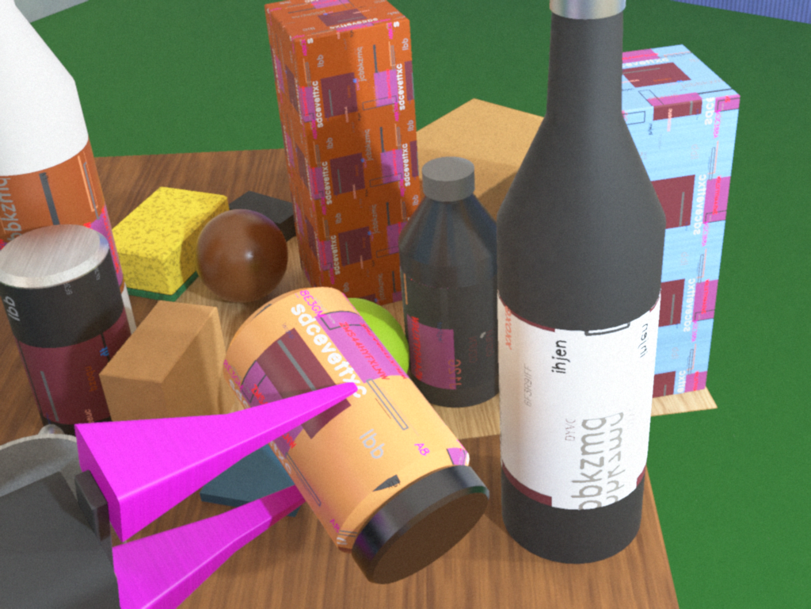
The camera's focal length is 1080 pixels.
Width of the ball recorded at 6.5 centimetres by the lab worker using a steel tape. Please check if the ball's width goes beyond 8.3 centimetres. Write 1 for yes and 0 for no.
0
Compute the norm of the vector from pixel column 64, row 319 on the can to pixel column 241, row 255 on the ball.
I get 15.8 centimetres.
